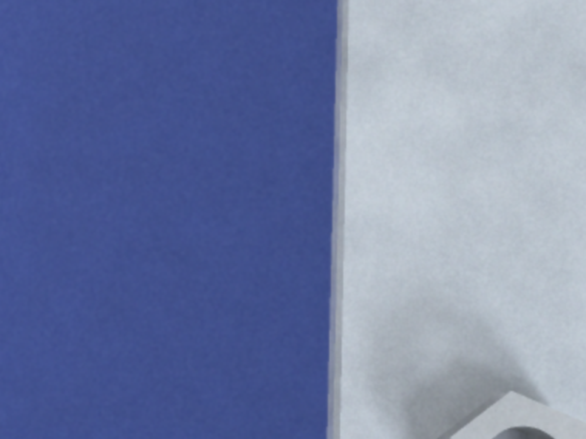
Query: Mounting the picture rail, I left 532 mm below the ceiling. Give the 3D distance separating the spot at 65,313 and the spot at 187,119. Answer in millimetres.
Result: Roughly 255 millimetres in a straight line.
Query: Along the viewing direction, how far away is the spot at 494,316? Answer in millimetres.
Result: That's 286 millimetres.
